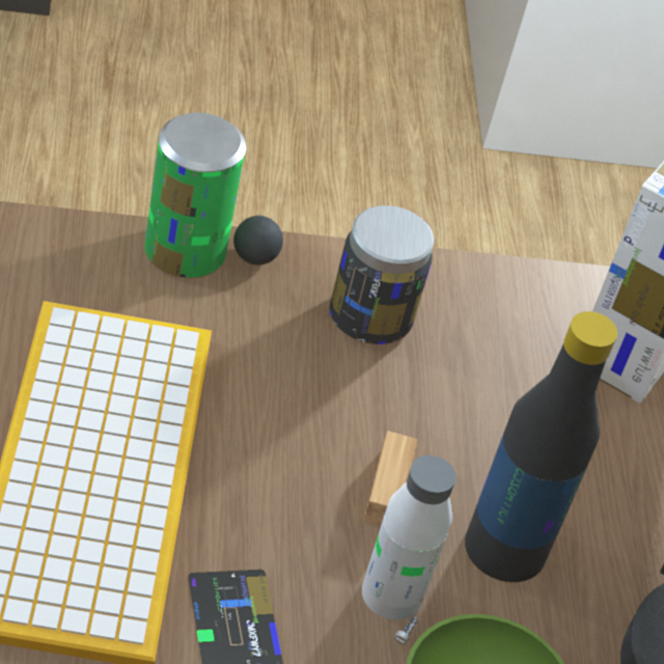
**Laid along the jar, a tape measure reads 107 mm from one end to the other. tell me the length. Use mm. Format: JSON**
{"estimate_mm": 107}

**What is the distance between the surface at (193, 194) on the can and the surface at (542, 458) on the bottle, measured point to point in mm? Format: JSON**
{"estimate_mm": 352}

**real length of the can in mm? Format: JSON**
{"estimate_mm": 133}

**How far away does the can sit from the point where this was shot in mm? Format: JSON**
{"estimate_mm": 1370}

